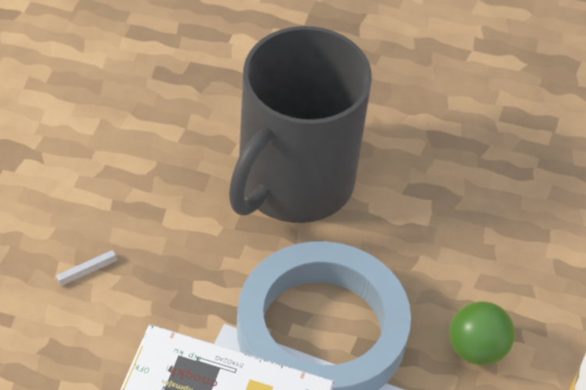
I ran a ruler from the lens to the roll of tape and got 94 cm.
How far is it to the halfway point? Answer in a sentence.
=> That would be 47 cm.
